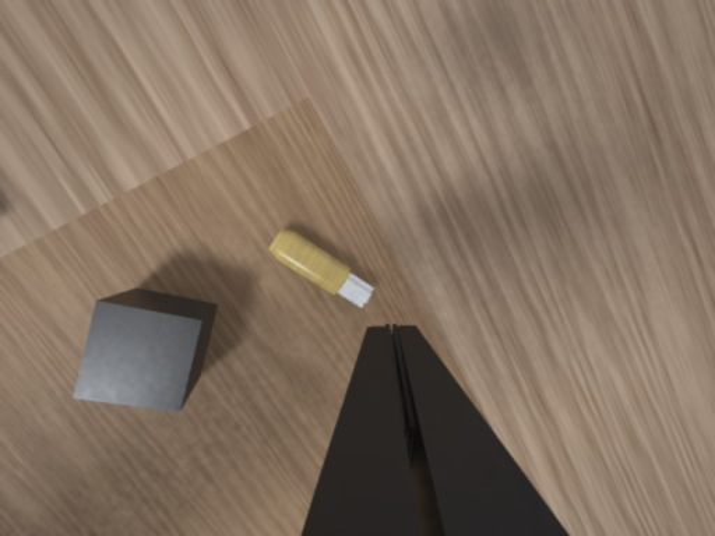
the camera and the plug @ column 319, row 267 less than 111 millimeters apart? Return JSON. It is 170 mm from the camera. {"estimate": false}
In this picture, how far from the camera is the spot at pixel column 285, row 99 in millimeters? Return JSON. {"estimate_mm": 173}
